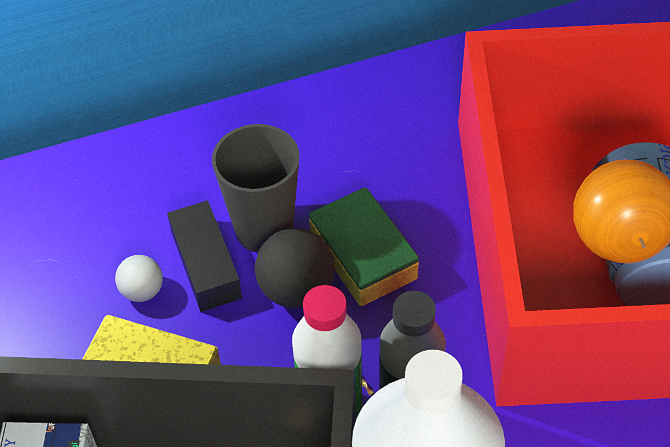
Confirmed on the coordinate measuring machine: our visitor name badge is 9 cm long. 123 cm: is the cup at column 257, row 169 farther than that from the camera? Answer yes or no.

no

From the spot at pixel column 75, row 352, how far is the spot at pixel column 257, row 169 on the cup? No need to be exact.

around 22 cm

